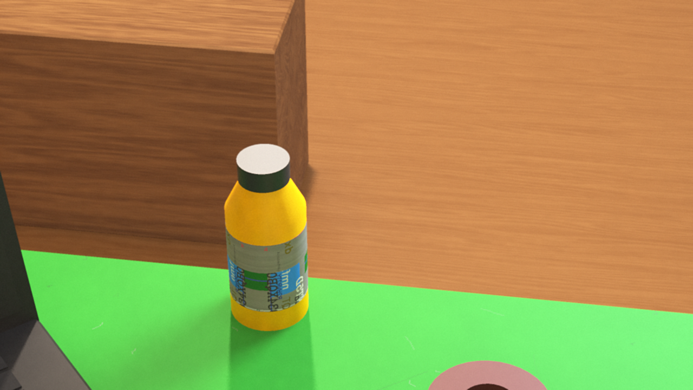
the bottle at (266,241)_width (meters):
0.046
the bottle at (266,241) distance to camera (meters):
0.797
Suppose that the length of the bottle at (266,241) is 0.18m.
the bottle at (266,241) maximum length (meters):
0.18
